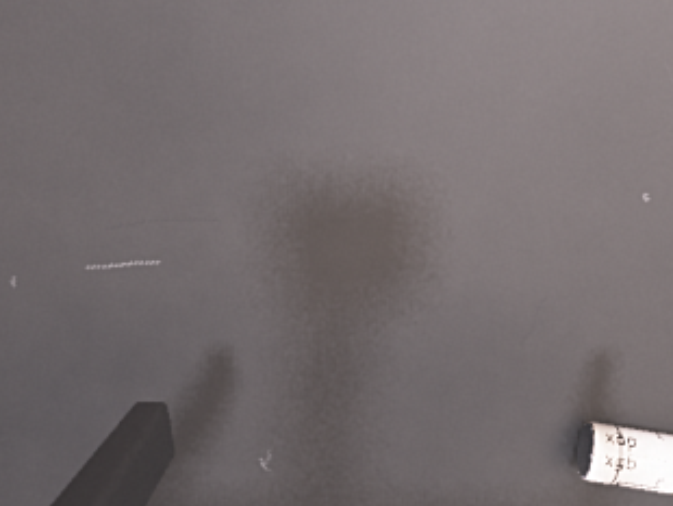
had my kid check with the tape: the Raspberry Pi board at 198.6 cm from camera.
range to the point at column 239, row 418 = 18.8 cm
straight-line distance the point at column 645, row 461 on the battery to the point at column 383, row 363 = 6.9 cm
